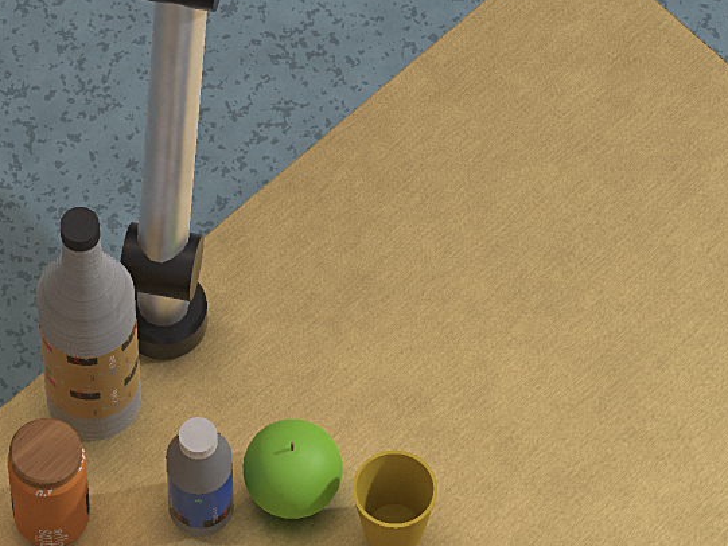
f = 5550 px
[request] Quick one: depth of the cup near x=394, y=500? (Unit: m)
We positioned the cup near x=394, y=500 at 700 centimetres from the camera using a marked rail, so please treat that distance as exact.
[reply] 7 meters
